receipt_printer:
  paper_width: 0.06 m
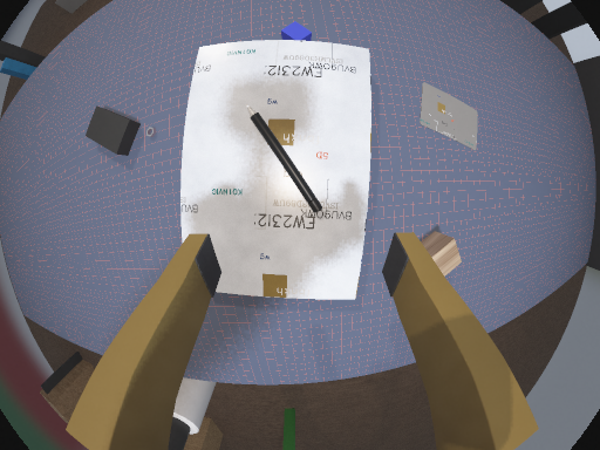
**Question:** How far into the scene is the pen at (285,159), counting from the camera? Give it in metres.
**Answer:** 0.154 m

